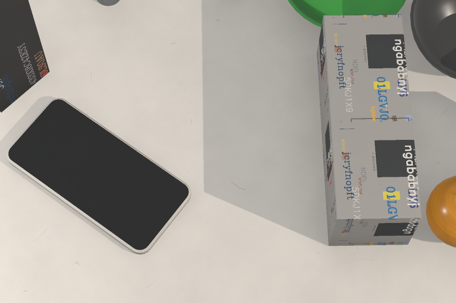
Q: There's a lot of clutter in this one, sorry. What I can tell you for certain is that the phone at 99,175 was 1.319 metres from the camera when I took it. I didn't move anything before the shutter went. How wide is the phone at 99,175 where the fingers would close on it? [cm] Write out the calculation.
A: Depth = 131.9 cm (given)
Endpoints: (73, 209), (123, 140)
Span in pixels = sqrt((123 - 73)^2 + (209 - 140)^2) = 85 px
Focal length: about 1100 px
Actual span = depth * span in pixels / focal length = 131.9 * 85 / 1100 = 10.2 cm
